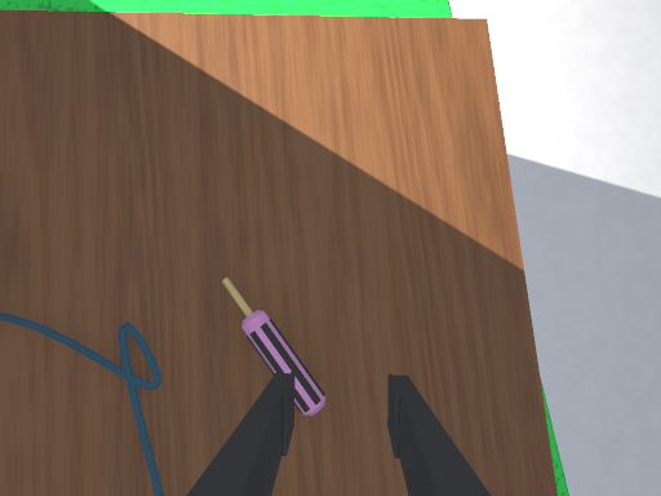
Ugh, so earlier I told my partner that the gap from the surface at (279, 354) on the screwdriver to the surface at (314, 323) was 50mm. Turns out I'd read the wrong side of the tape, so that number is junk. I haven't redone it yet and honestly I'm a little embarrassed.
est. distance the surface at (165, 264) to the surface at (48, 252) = 76mm
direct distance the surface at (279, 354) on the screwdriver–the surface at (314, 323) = 37mm
